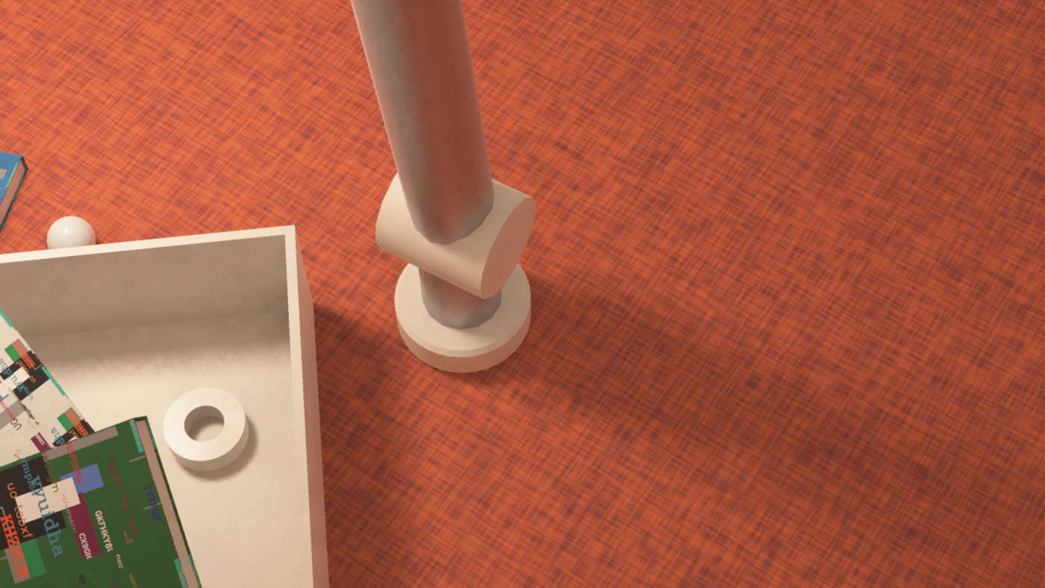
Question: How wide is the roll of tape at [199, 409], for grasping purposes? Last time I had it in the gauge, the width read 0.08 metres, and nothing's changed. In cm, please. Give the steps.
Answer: Real span ≈ 8.0 cm (your figure)
Answer: 8.0 cm
